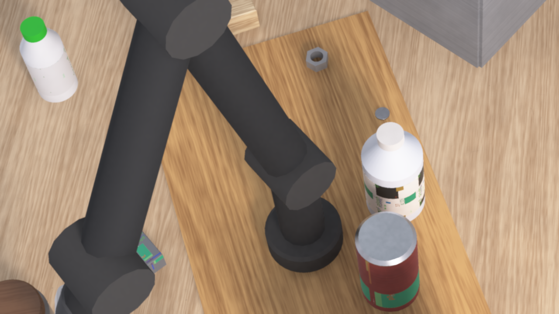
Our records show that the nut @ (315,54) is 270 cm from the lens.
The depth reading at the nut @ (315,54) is 270 cm.
